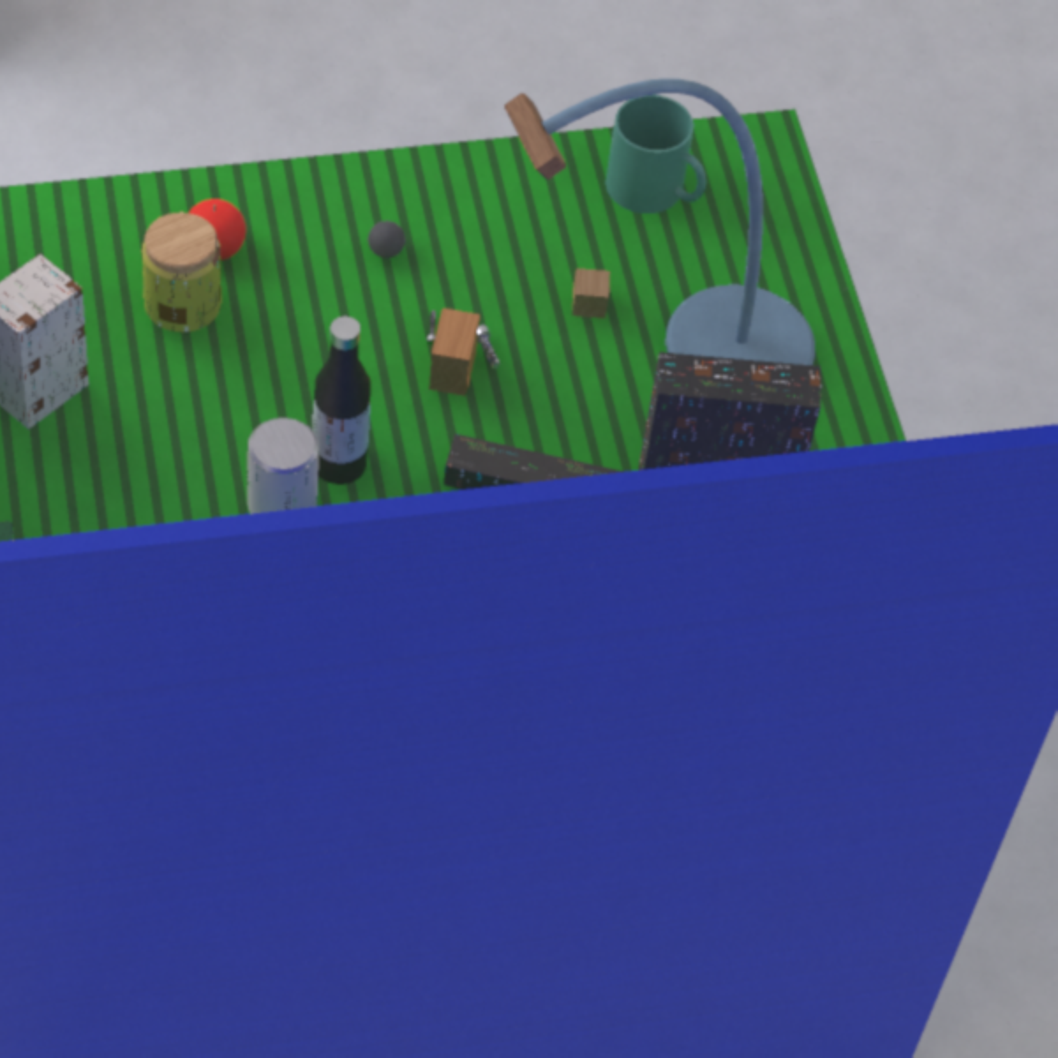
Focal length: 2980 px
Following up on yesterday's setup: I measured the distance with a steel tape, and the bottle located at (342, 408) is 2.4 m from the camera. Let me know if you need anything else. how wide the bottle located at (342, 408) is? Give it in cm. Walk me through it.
Distance from the camera ≈ 240.0 cm (from the question)
Edges: (314, 400), (368, 402)
Apparent size = √((368 - 314)² + (402 - 400)²) = 54 px
Actual size = distance from the camera × apparent size / focal length = 240.0 × 54 / 2980 = 4.3 cm
